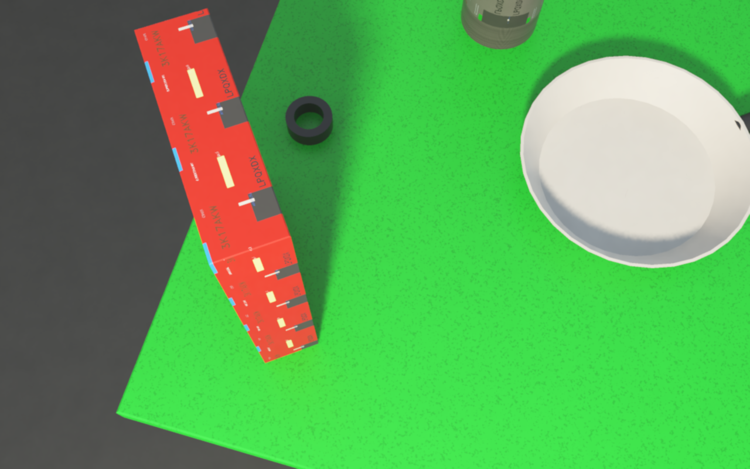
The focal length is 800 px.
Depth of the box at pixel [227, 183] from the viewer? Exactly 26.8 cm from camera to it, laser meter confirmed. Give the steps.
Distance = 26.8 cm, as given
No estimate is needed, so the answer is 26.8 cm.
